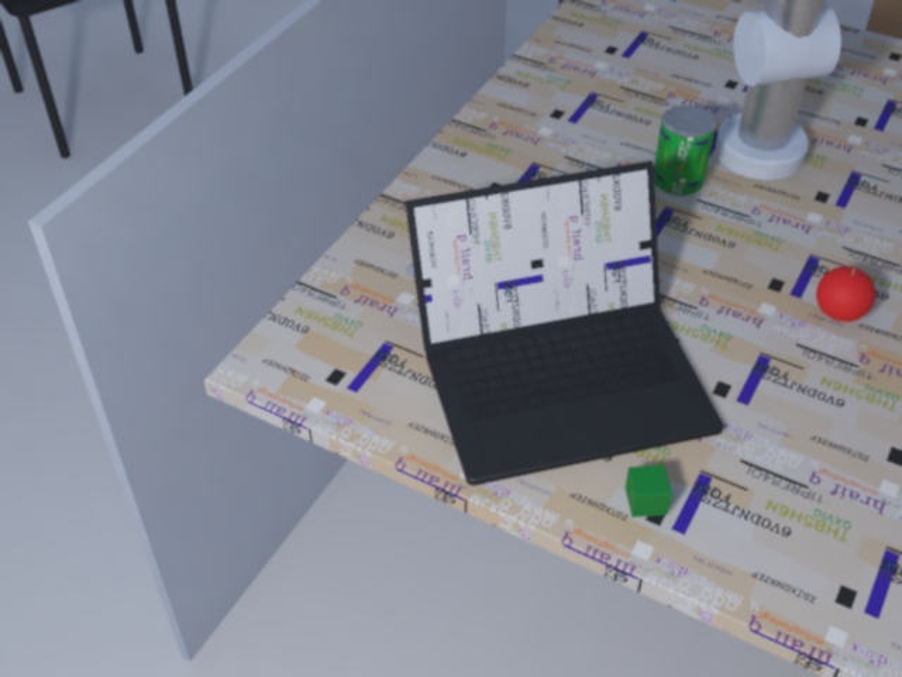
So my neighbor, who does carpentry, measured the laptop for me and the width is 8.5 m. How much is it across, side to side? About 0.31 m, going by the photo. Is 8.5 m a typo?
